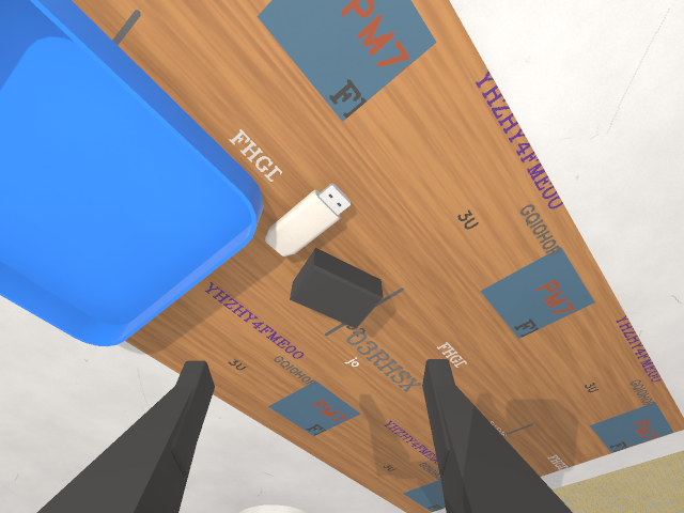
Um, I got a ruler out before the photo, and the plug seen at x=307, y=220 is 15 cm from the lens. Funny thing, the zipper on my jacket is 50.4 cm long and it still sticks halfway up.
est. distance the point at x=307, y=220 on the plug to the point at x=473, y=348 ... 11.4 cm
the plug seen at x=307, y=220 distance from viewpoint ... 15 cm
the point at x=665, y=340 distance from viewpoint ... 19.6 cm
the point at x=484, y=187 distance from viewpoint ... 14.8 cm
